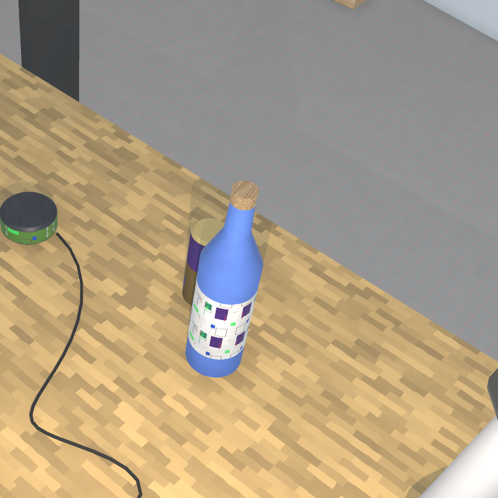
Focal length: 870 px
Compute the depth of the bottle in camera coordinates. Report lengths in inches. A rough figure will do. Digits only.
40
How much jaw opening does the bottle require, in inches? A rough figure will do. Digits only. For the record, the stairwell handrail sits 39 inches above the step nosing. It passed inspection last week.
3
